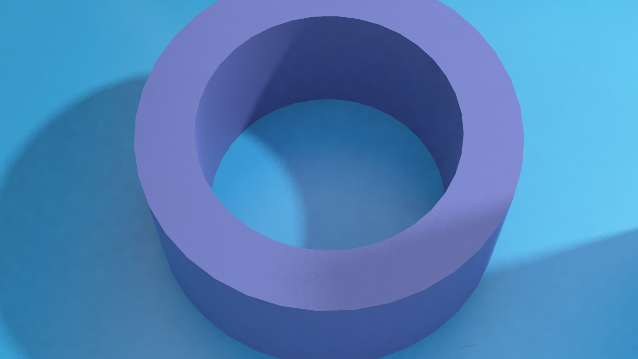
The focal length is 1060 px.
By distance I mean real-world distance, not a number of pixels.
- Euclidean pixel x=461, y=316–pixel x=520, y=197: 4.6 cm
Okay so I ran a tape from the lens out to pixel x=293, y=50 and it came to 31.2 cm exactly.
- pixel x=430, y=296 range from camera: 27.1 cm
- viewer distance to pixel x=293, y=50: 31.2 cm
